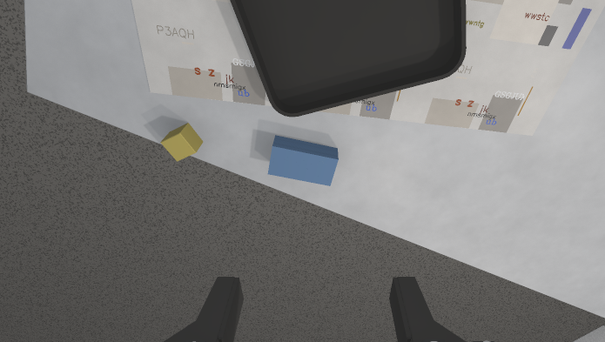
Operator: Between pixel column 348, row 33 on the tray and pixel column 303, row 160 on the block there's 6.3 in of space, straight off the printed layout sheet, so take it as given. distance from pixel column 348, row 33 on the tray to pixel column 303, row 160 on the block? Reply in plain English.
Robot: Straight line: 6.3 in.
